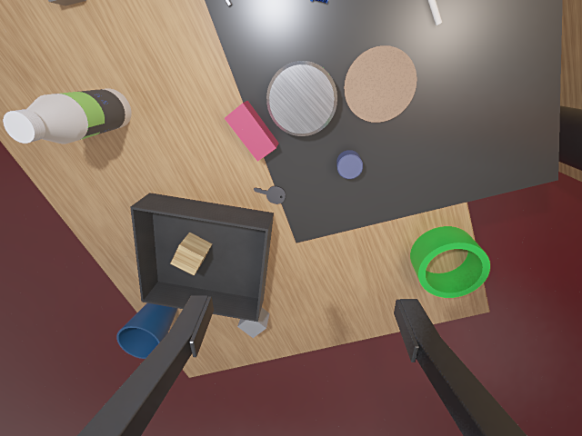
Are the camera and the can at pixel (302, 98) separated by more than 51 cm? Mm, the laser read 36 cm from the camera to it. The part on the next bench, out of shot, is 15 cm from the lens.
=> no
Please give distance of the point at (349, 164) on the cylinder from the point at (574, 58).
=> 60 cm
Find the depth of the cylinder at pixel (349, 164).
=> 40 cm
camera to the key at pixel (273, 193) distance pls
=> 45 cm
